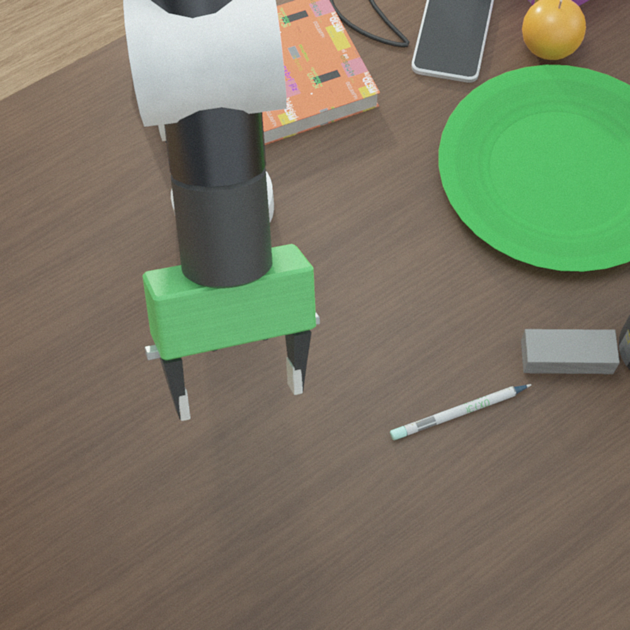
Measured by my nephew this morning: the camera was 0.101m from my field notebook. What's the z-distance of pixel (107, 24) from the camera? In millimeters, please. roughly 2078 mm
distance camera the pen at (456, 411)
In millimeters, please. roughly 937 mm
